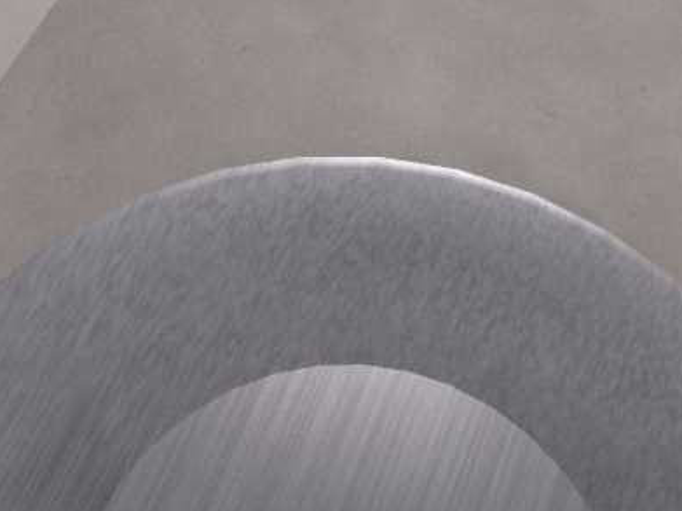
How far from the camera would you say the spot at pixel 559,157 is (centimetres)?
About 22.4 centimeters
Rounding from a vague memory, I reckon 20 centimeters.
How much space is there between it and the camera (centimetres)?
About 22.4 centimeters
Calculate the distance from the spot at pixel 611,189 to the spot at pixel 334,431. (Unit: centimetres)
About 10.1 centimeters
